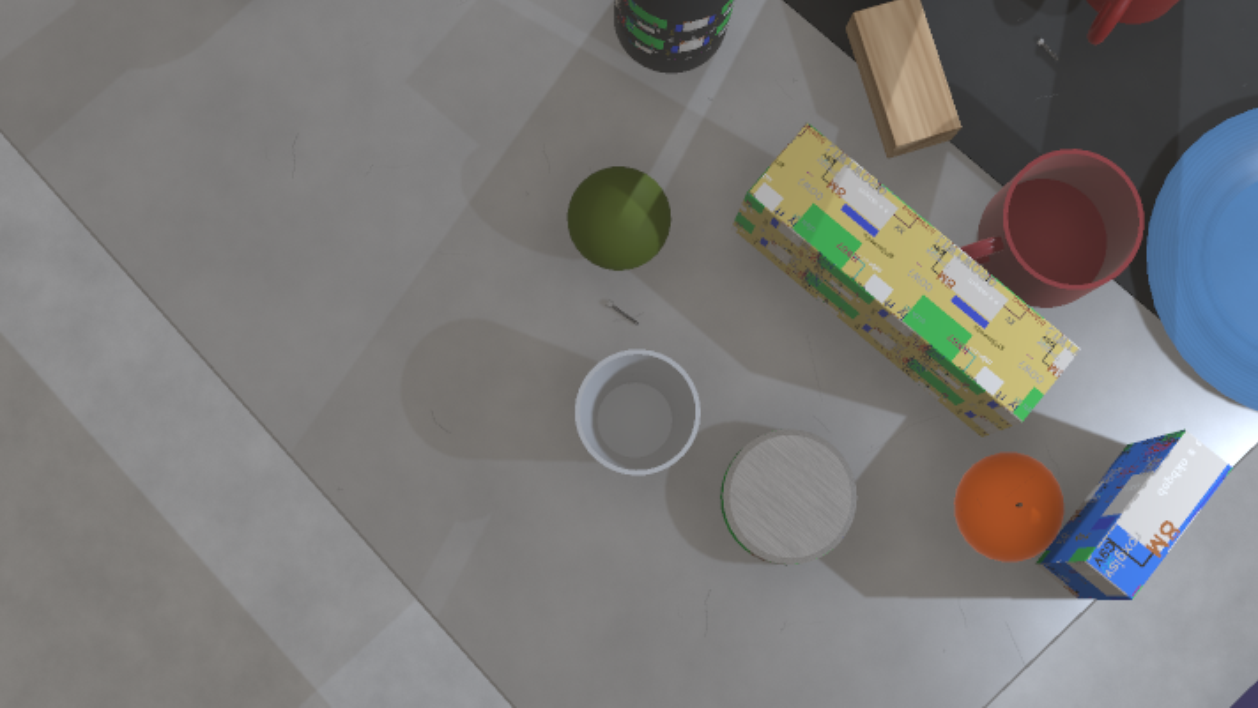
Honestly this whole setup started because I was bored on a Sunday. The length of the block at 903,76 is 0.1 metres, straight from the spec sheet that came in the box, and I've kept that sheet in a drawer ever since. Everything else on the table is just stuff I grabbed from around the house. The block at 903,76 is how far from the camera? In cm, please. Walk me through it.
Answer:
True span ≈ 10.0 cm (your figure)
Endpoints: (880, 5), (925, 145)
Span in pixels = sqrt((925 - 880)^2 + (145 - 5)^2) = 147 px
Focal length ≈ 2490 px
Distance = focal length * true span / span in pixels = 2490 * 10.0 / 147 = 169.4 cm
